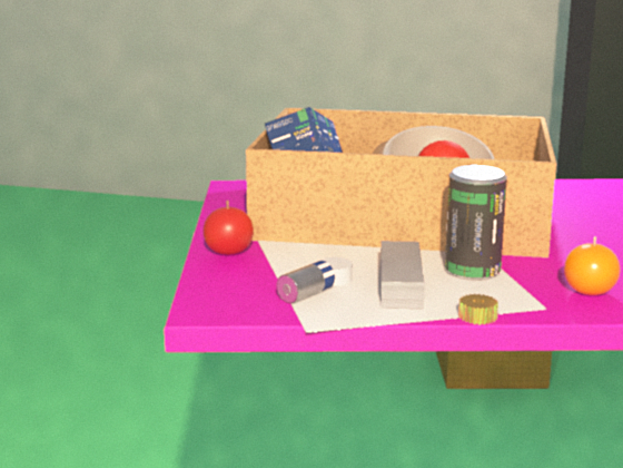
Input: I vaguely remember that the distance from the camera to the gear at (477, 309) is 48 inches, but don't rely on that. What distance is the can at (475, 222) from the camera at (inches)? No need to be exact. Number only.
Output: 44
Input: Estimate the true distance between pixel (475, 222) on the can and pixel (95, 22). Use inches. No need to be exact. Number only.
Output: 134
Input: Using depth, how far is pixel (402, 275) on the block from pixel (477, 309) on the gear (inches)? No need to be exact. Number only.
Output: 4
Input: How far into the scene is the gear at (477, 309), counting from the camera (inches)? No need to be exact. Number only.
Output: 40
